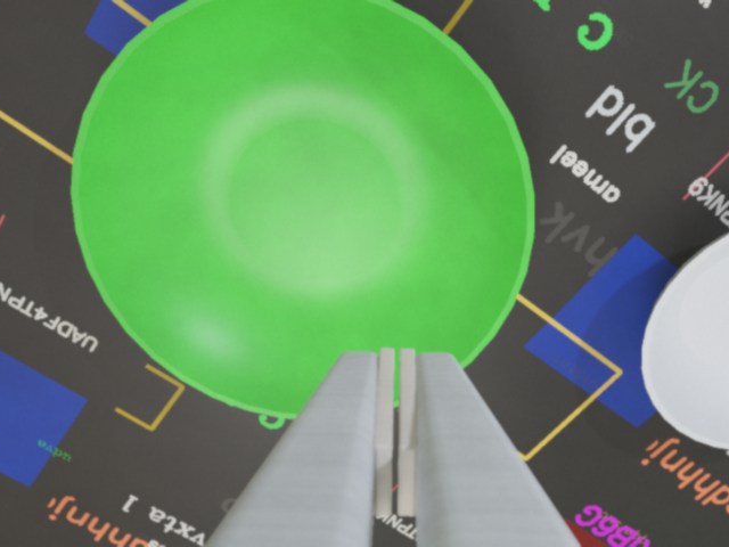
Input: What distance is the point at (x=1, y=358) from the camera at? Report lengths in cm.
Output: 33.1cm
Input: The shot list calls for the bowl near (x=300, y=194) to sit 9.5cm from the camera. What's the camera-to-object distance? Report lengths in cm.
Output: 28cm
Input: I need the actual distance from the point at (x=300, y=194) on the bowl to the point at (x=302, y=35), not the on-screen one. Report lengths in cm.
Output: 7.1cm
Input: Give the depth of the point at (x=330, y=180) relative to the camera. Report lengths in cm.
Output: 27.7cm
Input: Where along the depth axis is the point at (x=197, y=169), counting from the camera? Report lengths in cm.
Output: 27.6cm
